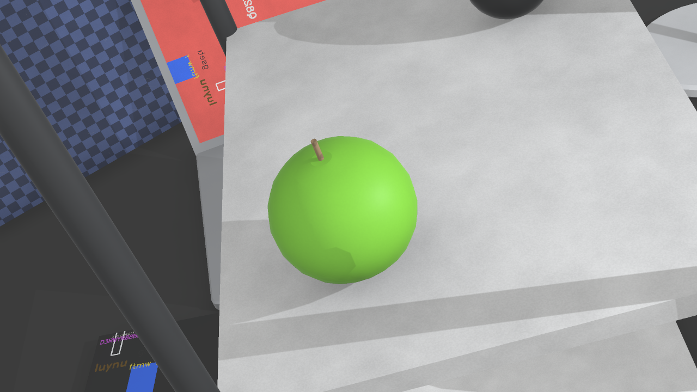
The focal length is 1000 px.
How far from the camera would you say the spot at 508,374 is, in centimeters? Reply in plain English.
The spot at 508,374 has a depth from the camera of 71.9 centimetres.
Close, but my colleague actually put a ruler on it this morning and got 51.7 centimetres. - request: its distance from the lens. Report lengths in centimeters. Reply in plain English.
Along the camera's viewing axis, the spot at 508,374 is 51.7 centimetres out.
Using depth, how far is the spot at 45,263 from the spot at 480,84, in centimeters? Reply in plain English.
The direct distance between the spot at 45,263 and the spot at 480,84 works out to 44.4 centimetres.
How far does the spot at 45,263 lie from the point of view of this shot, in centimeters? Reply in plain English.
The range from the camera to the spot at 45,263 is 72.1 centimetres.
